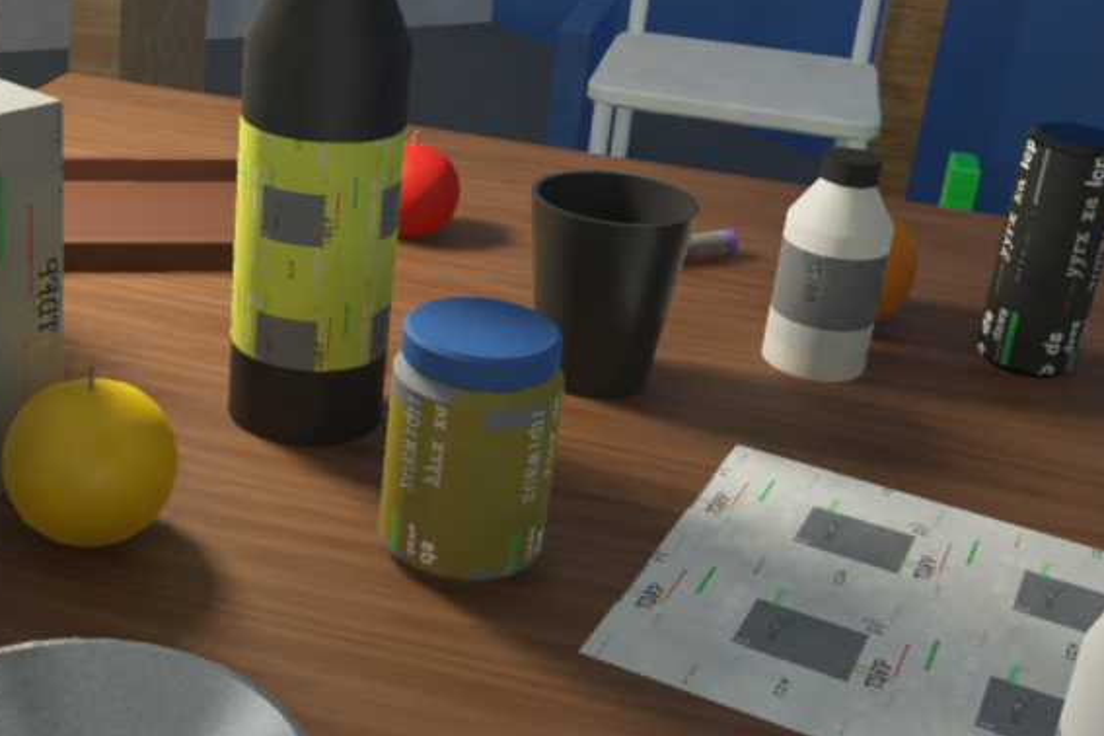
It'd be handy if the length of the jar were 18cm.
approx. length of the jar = 11.7cm.
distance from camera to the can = 86.1cm.
